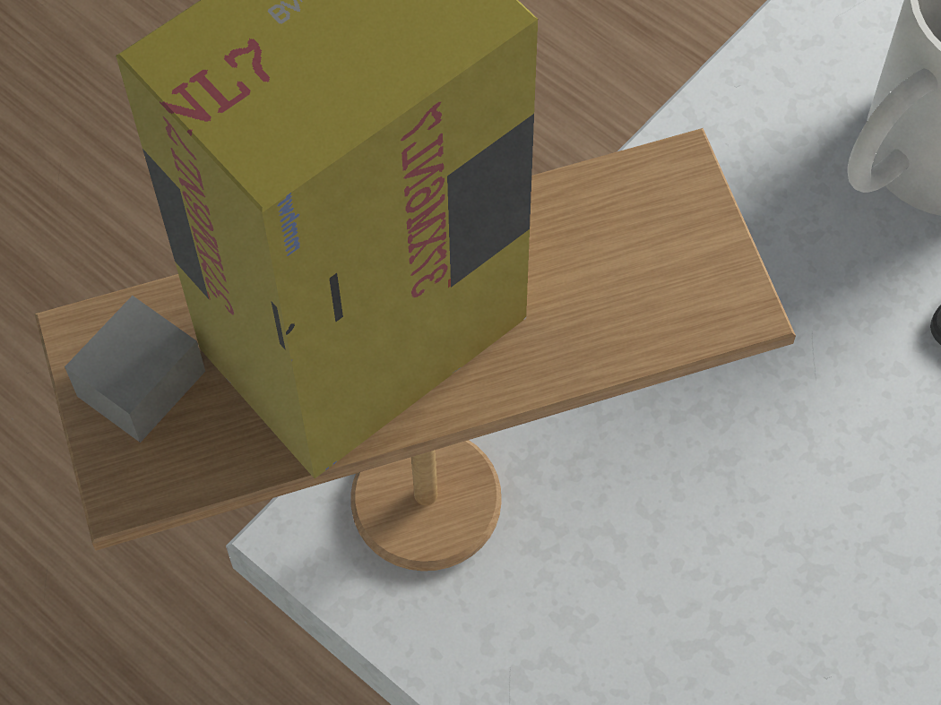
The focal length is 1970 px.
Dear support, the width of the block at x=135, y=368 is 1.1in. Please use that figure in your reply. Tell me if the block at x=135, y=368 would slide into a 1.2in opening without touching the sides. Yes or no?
Yes.
